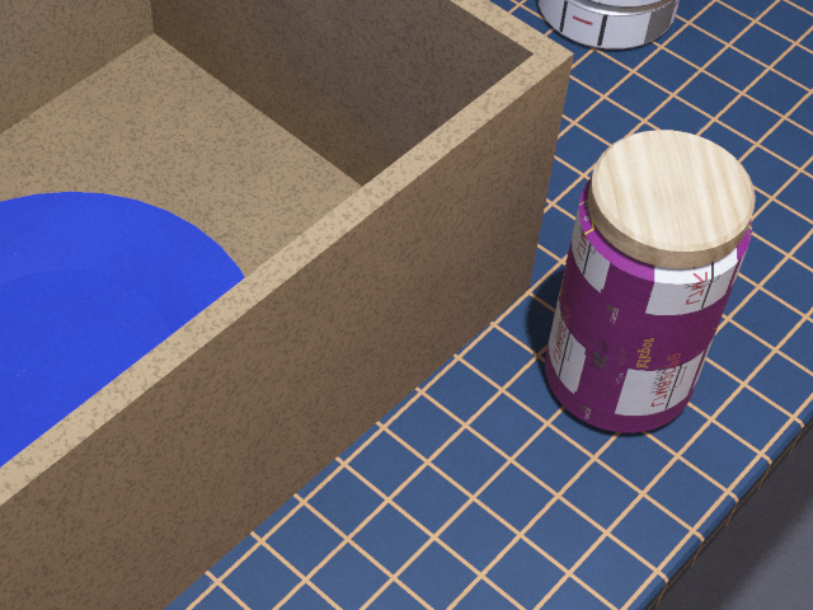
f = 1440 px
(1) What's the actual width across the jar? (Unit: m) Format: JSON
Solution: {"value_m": 0.073}
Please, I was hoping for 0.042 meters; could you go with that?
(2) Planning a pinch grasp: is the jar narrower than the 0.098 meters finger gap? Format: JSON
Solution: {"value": true}
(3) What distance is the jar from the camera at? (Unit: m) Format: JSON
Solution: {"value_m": 0.609}
